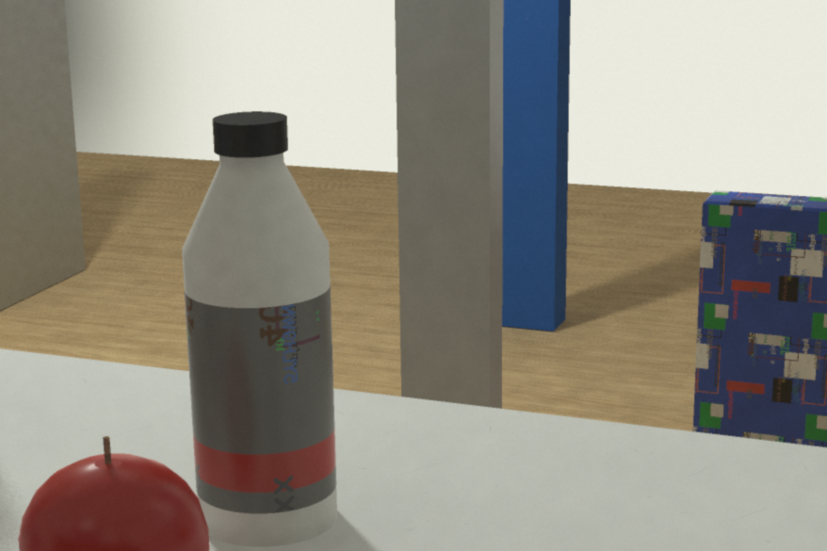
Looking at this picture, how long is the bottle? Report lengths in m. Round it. 0.18
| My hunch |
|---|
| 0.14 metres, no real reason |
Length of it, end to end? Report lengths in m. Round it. 0.18
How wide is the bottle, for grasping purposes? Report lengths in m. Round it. 0.06
